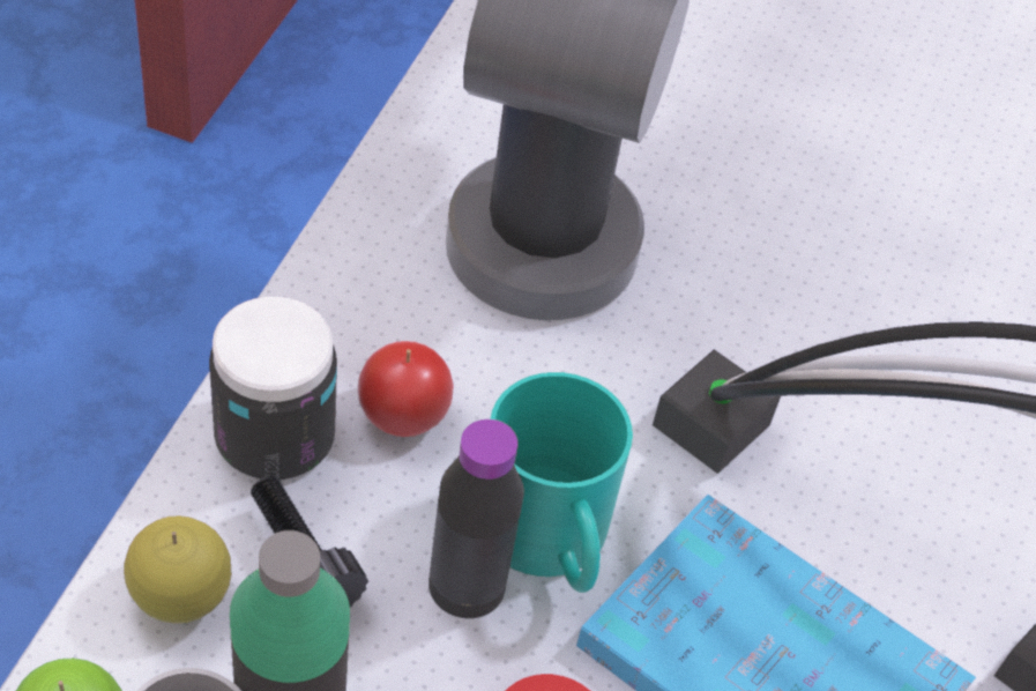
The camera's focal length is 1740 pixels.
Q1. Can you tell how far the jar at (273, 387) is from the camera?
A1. 1008 millimetres

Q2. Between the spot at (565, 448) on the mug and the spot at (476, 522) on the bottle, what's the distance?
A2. 145 millimetres

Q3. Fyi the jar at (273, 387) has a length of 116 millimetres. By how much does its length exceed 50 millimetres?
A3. 66 millimetres

